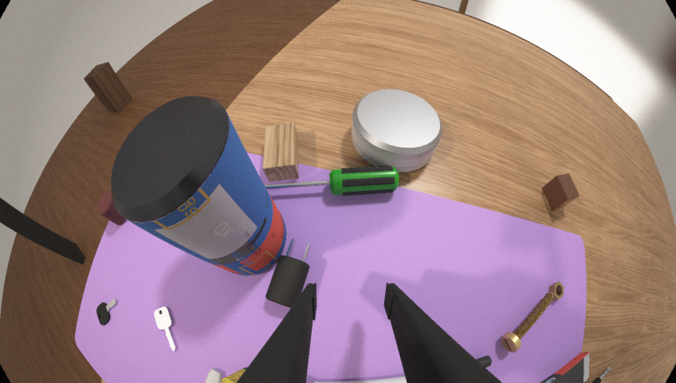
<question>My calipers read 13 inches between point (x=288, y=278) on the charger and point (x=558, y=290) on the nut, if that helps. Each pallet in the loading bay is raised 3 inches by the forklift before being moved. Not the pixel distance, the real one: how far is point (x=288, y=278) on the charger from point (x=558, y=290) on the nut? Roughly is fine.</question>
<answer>13 inches</answer>
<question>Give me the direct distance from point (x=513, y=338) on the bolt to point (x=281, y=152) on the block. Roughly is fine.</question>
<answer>13 inches</answer>
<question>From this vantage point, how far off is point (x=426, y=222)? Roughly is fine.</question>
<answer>10 inches</answer>
